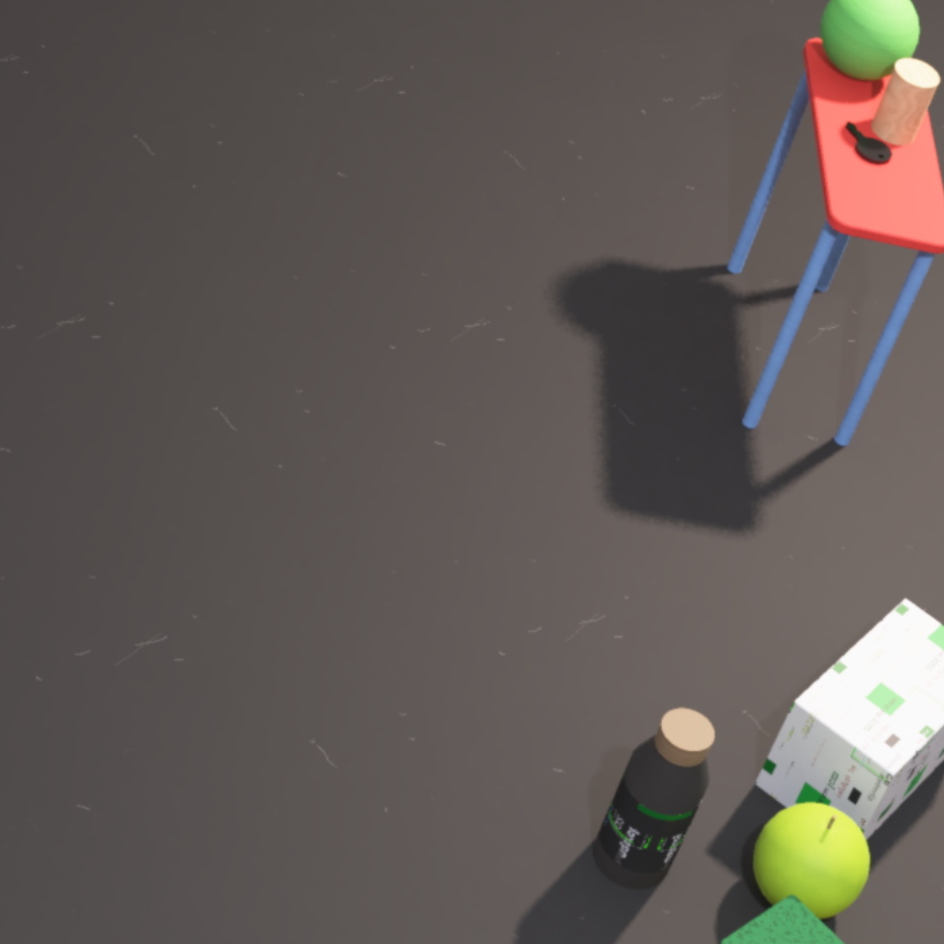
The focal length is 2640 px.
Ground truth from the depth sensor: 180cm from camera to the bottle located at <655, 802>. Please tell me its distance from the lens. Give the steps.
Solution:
Distance: about 180.0 cm (your figure)
So the depth is 180.0 cm.
